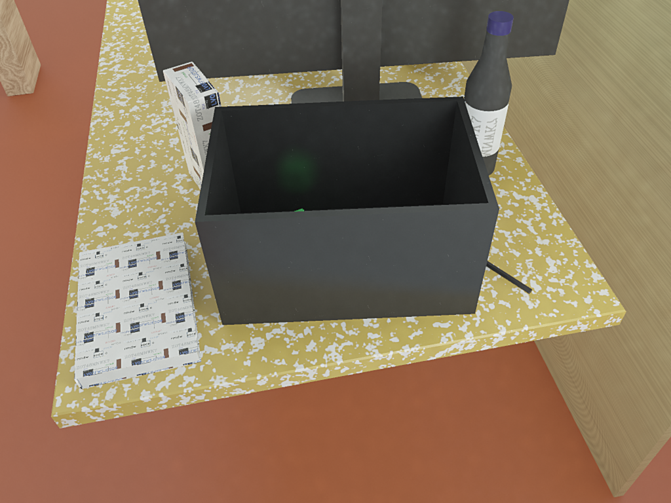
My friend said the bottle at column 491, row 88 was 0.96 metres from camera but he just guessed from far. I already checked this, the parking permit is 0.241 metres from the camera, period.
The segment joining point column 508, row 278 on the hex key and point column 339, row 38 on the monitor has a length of 0.429 metres.
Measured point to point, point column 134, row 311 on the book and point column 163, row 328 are 0.046 metres apart.
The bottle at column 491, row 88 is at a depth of 0.79 metres.
